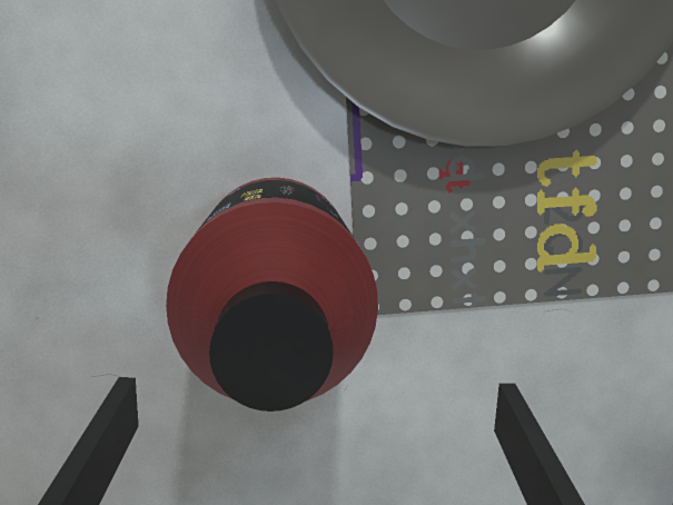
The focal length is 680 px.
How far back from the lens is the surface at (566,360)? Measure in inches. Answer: About 12.6 inches
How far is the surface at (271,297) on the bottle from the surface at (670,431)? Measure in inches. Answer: About 10.2 inches
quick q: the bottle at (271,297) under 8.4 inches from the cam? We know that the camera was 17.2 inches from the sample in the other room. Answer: Yes
